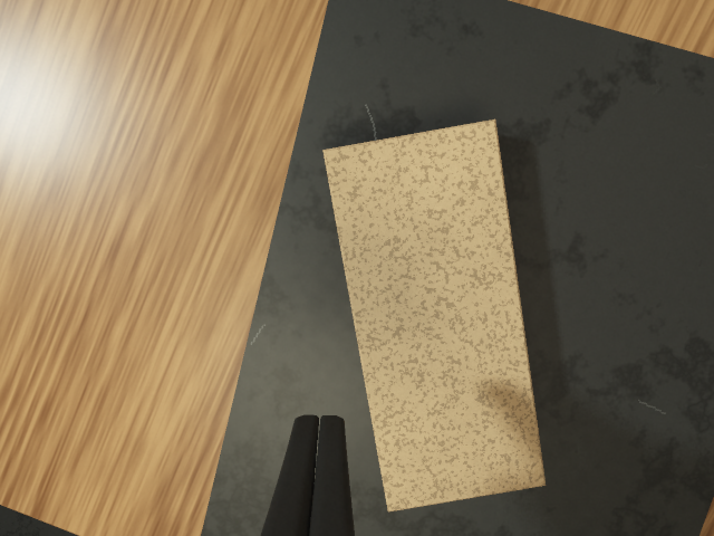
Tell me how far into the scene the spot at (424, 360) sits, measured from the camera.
about 21.8 cm
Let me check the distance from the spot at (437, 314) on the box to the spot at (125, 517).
about 17.9 cm
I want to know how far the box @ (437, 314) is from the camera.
about 21.6 cm
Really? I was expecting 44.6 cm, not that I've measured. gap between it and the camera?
about 21.6 cm
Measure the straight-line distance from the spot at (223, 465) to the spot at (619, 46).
about 25.5 cm
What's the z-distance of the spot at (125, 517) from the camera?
about 26.2 cm
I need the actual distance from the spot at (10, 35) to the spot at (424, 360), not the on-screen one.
about 21.8 cm
